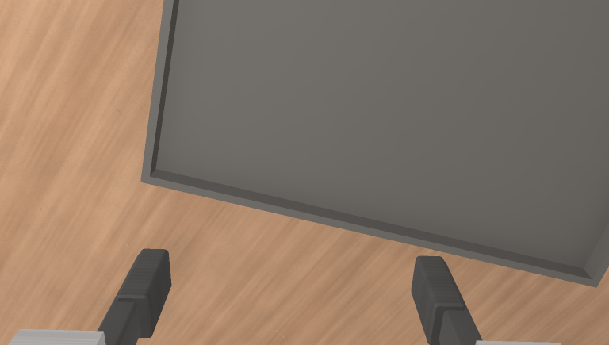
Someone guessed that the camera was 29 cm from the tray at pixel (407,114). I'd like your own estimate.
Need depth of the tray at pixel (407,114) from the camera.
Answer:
24.9 cm.
